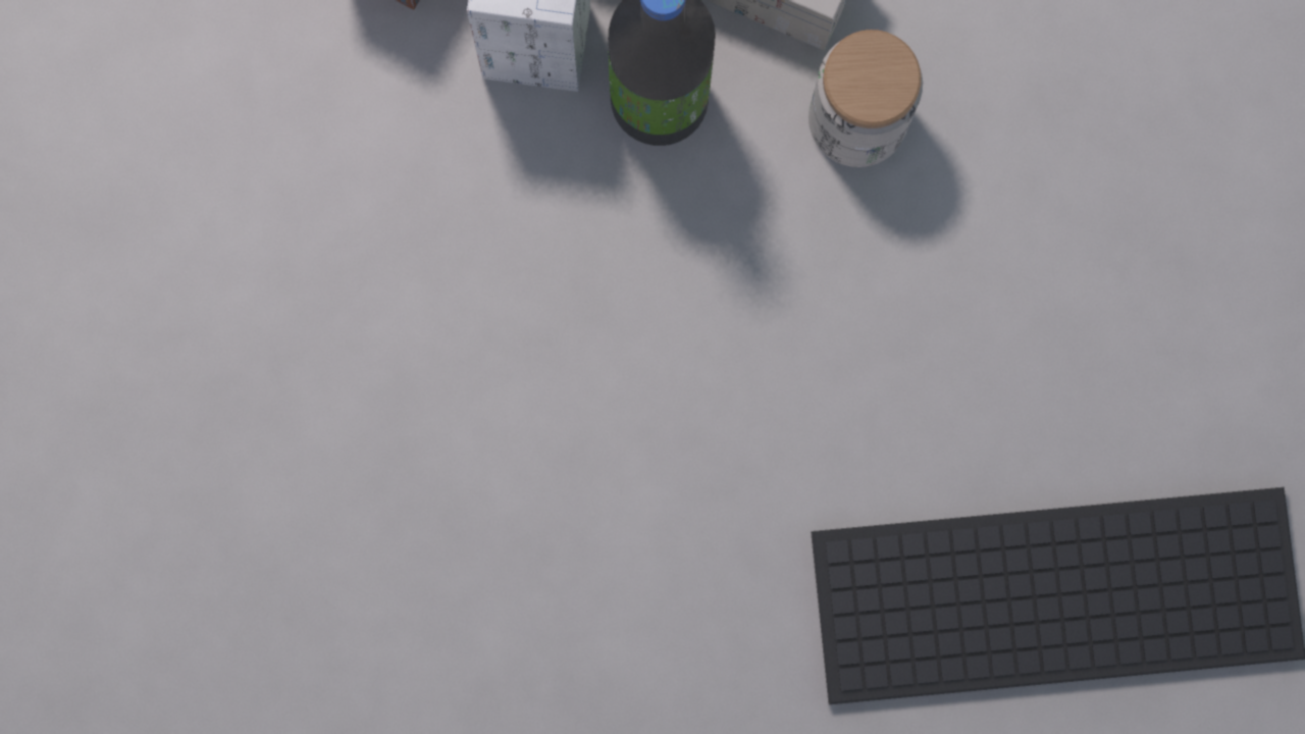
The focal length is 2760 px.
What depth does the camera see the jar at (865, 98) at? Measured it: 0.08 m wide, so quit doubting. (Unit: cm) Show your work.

Real span: about 8.0 cm (given)
Edges: (817, 77), (912, 119)
Apparent span = sqrt((912 - 817)^2 + (119 - 77)^2) = 104 px
Depth = focal length * real span / apparent span = 2760 * 8.0 / 104 = 212.3 cm
